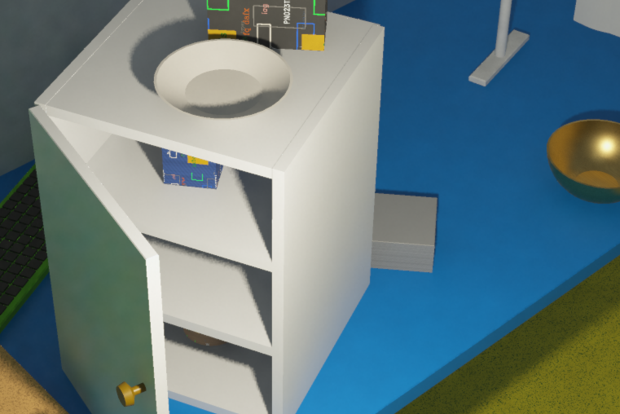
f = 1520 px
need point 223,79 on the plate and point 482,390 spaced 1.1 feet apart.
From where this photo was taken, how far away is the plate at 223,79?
approximately 5.7 feet
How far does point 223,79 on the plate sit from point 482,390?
approximately 4.4 feet
